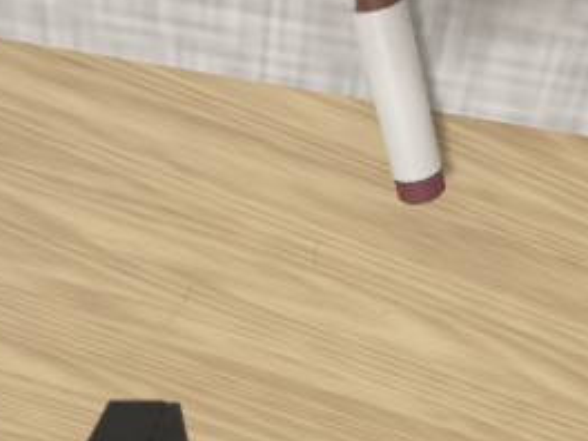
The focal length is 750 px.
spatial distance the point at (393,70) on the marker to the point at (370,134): 3.3 cm
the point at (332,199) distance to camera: 27.2 cm
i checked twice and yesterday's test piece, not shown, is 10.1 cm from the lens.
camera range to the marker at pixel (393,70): 23 cm
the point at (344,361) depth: 30.6 cm
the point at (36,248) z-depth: 29.8 cm
